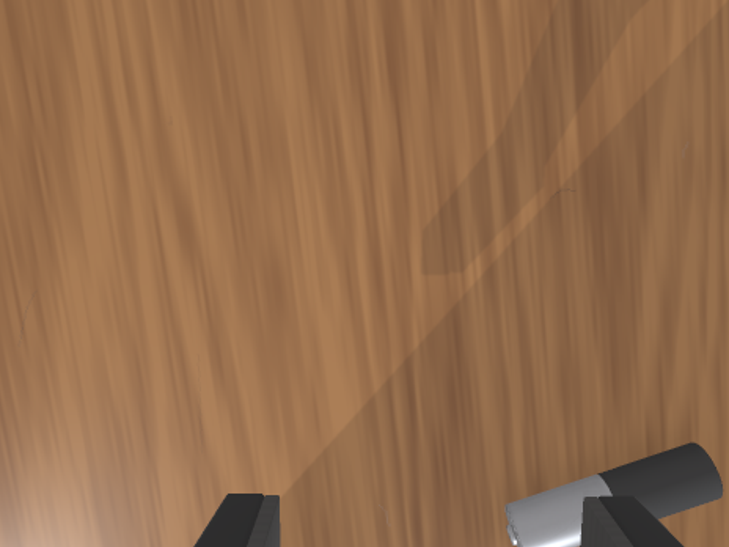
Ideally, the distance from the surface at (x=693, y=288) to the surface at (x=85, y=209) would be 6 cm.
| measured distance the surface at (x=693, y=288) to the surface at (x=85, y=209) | 15 cm |
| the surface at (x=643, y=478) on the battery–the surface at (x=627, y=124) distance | 8 cm |
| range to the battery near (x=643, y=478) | 15 cm |
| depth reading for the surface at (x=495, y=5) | 15 cm |
